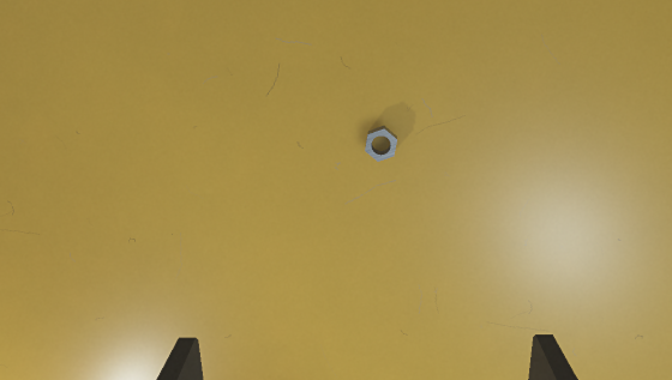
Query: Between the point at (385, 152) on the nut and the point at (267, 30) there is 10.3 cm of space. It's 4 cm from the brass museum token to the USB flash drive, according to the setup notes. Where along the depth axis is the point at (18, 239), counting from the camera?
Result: 44.4 cm
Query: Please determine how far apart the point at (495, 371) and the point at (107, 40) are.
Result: 34.4 cm
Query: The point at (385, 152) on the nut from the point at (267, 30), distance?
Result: 10.3 cm
